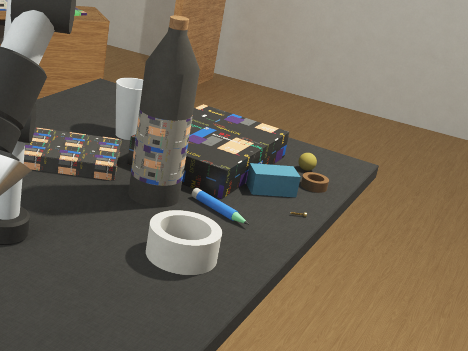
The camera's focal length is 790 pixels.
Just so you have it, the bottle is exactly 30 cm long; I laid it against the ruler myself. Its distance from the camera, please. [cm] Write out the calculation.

True size ≈ 30.0 cm, as given
Edges: (150, 205), (180, 16)
Size in the image = √((180 - 150)² + (205 - 16)²) = 191 px
Depth = focal length × true size / size in the image = 790 × 30.0 / 191 = 124.1 cm
